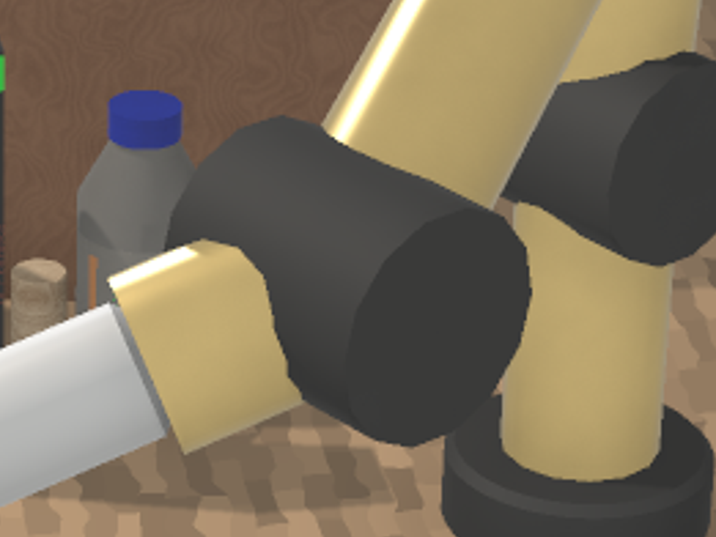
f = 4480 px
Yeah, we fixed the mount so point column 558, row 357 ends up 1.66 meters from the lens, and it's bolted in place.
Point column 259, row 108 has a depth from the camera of 1.84 meters.
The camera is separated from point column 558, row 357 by 1.66 meters.
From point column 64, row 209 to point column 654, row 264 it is 0.32 meters.
